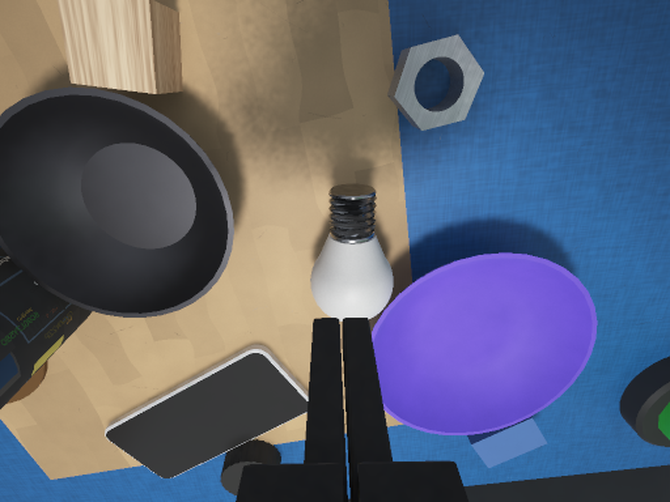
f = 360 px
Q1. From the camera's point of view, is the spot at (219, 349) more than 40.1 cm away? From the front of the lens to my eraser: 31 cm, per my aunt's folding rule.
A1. no

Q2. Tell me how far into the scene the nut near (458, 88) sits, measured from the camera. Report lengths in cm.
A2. 18.4 cm from the camera.

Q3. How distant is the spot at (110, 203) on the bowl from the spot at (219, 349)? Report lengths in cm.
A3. Looks like 12.3 cm.

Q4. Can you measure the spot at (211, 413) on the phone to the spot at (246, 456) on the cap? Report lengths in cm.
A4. It comes to 4.9 cm.

